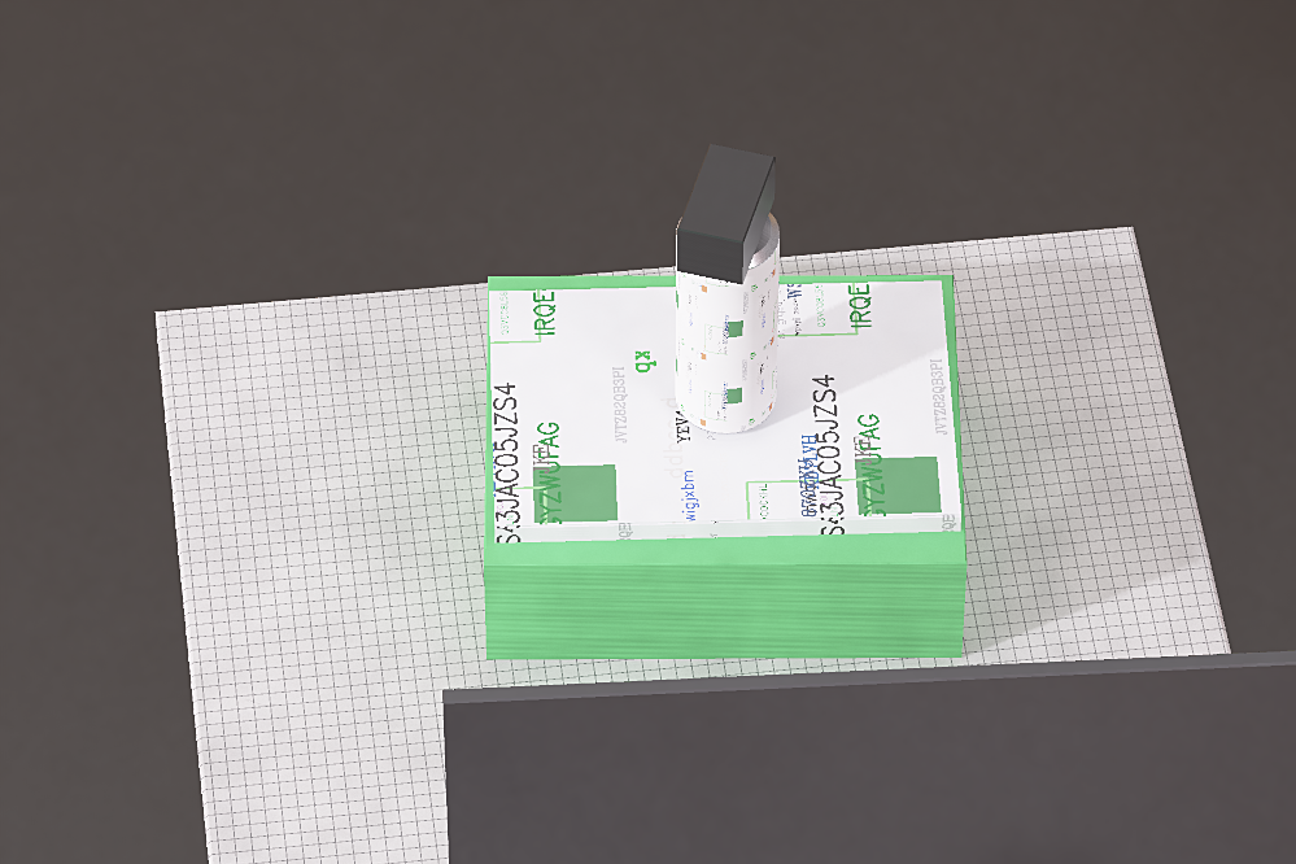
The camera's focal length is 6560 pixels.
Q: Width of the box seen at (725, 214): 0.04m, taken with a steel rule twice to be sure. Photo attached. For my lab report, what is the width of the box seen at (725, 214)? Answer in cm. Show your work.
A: Physical span = 4.0 cm (from the question)
No estimate is needed, so the answer is 4.0 cm.
